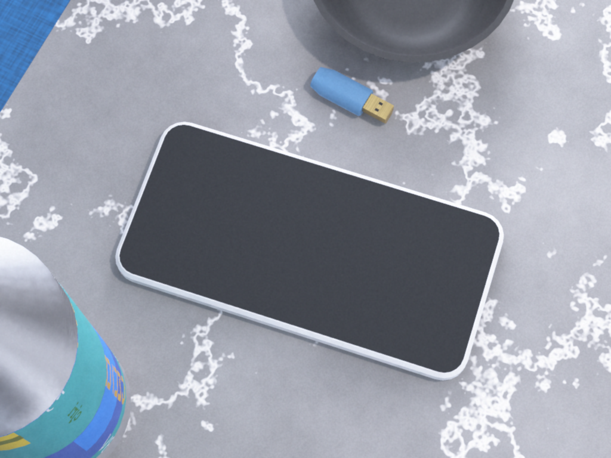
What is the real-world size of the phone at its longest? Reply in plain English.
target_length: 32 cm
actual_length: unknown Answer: Approximately 15.9 cm.
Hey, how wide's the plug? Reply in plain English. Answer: roughly 1.3 cm
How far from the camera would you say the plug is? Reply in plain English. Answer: Estimated at 55.2 cm.
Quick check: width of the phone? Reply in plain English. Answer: Looks like 7.7 cm.
